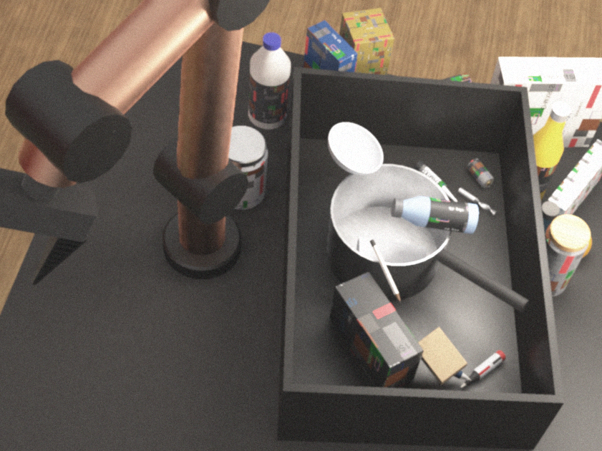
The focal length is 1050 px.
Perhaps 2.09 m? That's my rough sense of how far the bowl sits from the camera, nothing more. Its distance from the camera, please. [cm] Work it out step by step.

True size ~ 9.8 cm
Edges: (332, 127), (375, 169)
Size in pixels = sqrt((375 - 332)**2 + (169 - 127)**2) = 60 px
Depth = focal length * true size / size in pixels = 1050 * 9.8 / 60 = 171.5 cm
